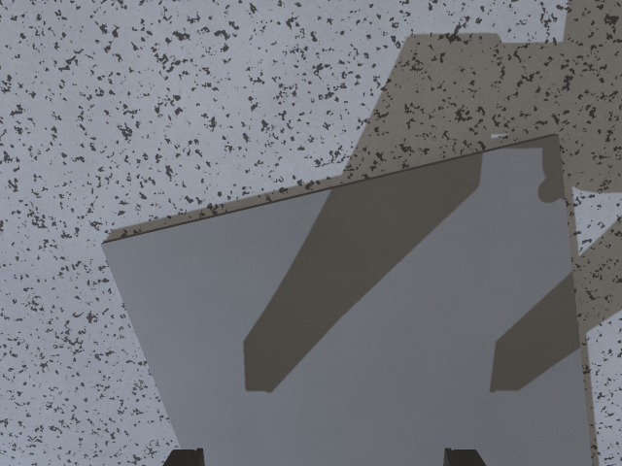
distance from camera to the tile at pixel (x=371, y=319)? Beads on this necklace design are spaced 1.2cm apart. 11.3cm
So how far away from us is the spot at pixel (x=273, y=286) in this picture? 11.1cm
